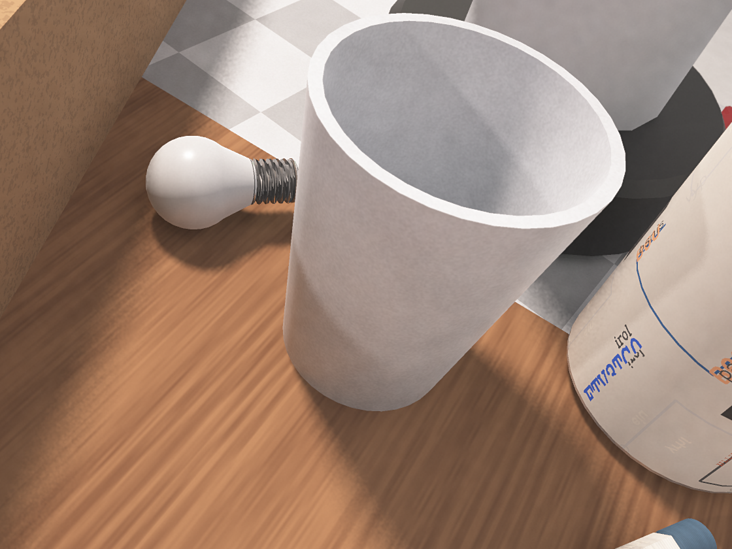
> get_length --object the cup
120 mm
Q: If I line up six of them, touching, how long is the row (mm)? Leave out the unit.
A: 720
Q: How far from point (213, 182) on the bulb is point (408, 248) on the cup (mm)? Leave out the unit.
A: 116
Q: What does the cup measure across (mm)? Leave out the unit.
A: 84
